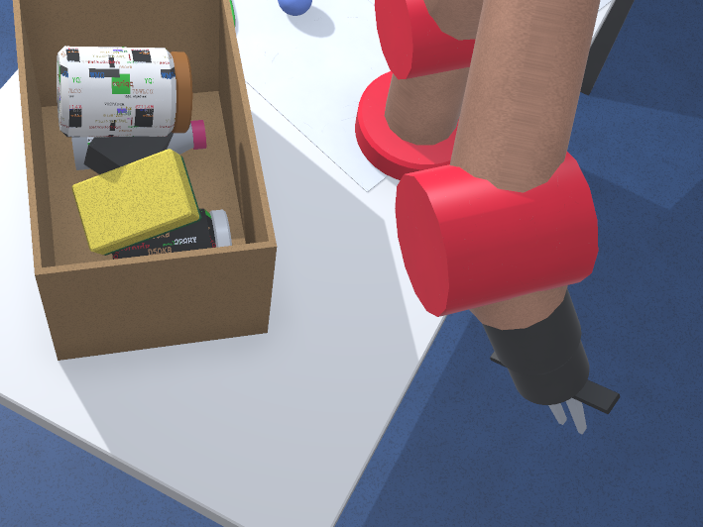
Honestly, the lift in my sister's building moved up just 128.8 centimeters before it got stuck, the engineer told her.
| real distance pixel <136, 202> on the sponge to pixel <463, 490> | 88.5 centimeters |
